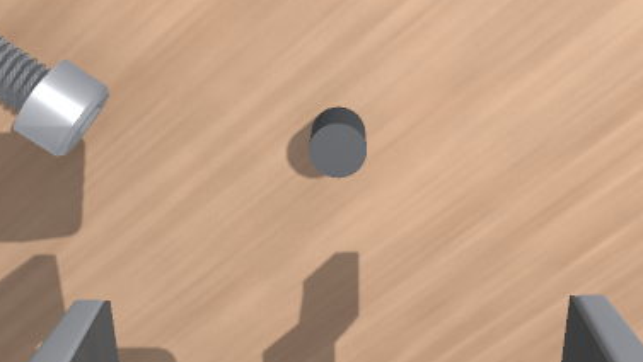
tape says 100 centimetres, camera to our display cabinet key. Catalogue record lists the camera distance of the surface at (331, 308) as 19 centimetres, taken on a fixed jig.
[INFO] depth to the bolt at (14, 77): 15 centimetres
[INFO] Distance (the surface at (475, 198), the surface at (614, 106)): 4 centimetres
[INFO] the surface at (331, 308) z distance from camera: 19 centimetres
